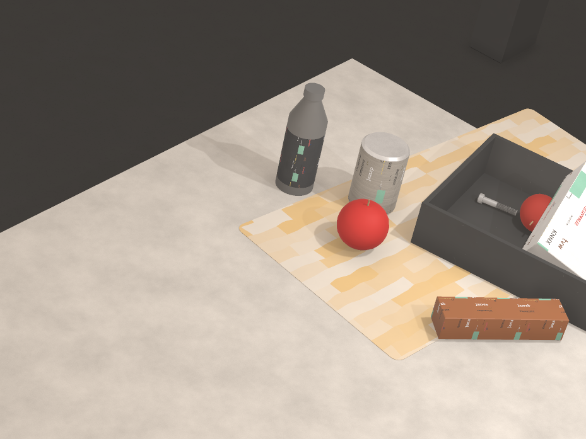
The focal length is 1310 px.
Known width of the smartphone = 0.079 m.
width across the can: 0.07 m
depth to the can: 1.93 m
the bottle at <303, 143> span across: 0.06 m
